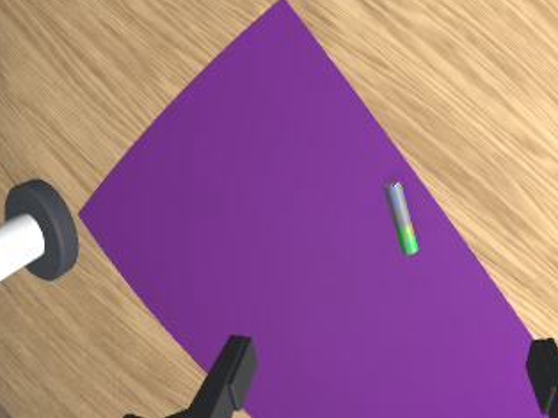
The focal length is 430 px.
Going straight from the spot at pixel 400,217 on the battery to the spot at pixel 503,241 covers 7 centimeters.
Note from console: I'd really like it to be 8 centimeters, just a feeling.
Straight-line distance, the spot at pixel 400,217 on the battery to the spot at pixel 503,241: 7 centimeters.
